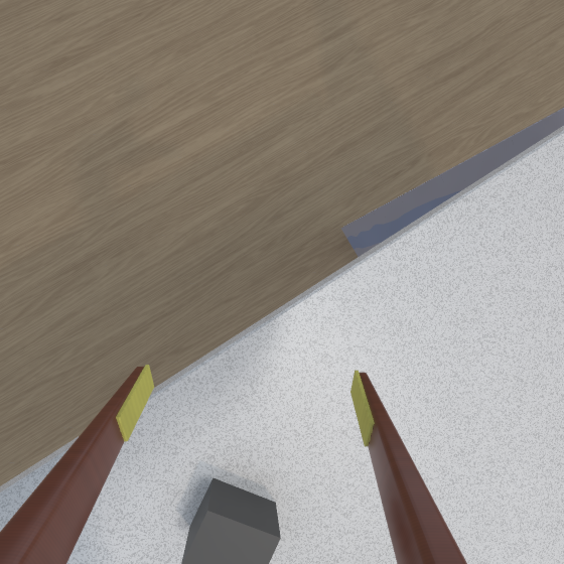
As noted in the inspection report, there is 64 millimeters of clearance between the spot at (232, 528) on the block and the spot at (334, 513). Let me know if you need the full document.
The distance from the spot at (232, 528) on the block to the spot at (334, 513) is 64 millimeters.
